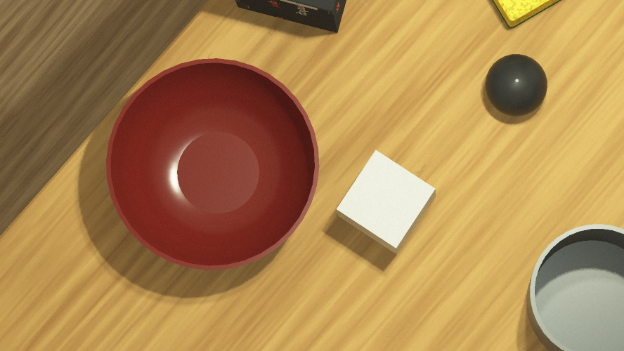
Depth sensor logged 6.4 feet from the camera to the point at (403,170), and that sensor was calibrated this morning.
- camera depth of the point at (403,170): 6.4 feet.
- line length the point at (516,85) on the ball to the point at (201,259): 0.8 feet.
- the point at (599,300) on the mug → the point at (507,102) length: 0.5 feet.
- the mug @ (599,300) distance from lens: 6.5 feet.
